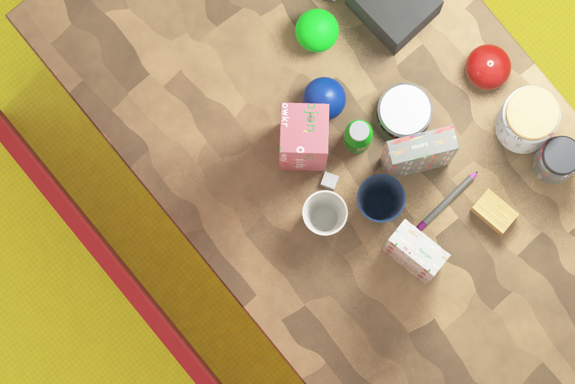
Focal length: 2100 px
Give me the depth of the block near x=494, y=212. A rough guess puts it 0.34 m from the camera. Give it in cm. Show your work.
Real size ≈ 4.2 cm
Edge pixels: (485, 222), (503, 201)
Size in the image = √((503 - 485)² + (222 - 201)²) = 28 px
Distance = focal length × real size / size in the image = 2100 × 4.2 / 28 = 315.0 cm
